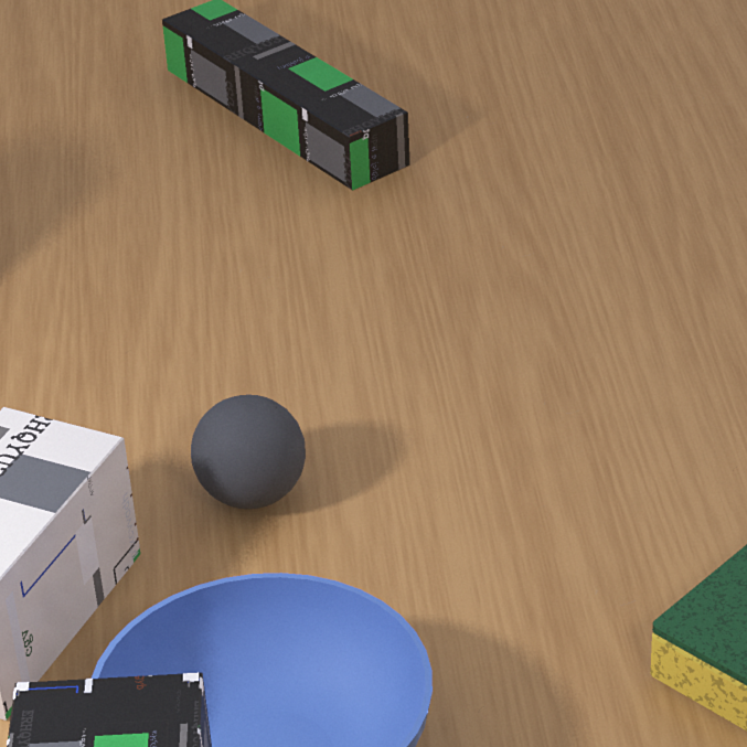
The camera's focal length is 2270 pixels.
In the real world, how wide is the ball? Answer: Approximately 5.5 centimetres.
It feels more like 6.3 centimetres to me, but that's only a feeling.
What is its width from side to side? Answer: About 5.5 centimetres across.
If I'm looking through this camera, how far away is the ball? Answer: Somewhere near 109.6 centimetres.
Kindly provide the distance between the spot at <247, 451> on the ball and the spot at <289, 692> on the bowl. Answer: That's roughly 13.3 centimetres.
